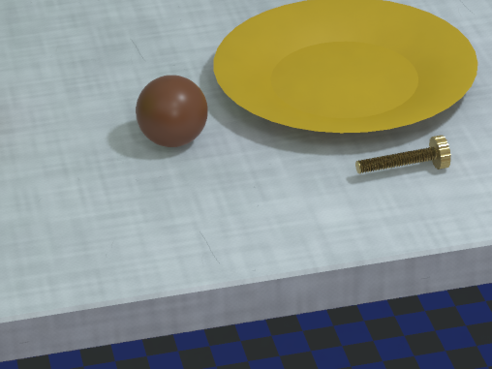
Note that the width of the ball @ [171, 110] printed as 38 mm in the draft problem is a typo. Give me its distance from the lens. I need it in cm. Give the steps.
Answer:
Real size ≈ 4.1 cm
Edge pixels: (136, 110), (206, 110)
Size in pixels = 206 − 136 = 70 px
Focal length ≈ 1760 px
Distance = focal length × real size ÷ size in pixels = 1760 × 4.1 ÷ 70 = 103.1 cm
